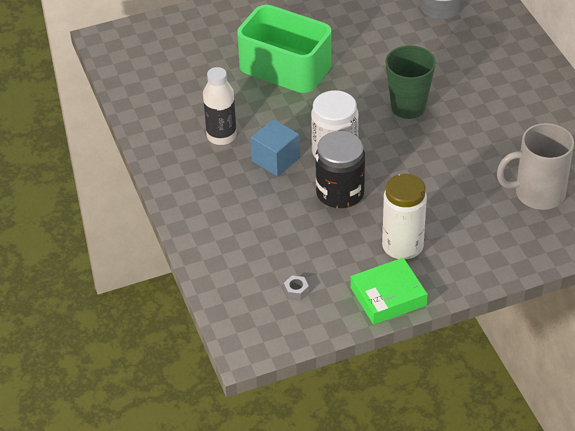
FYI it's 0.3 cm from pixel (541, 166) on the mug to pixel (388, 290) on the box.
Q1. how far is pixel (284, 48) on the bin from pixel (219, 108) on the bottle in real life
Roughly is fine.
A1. about 0.3m

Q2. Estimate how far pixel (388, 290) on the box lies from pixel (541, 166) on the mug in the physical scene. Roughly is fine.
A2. That 0.3 cm doesn't fit this picture. I'd estimate 0.3m.

